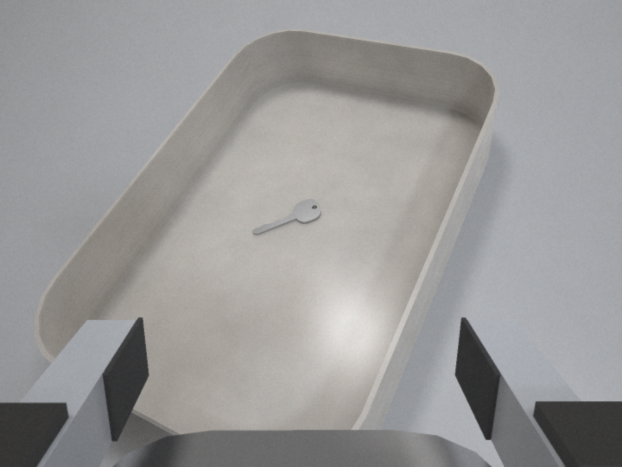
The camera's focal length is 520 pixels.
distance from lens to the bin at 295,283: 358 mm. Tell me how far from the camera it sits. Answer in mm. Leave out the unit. 358
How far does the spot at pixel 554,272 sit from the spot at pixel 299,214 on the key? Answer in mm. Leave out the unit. 178
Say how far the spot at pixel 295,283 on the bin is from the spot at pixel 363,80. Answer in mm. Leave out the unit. 195
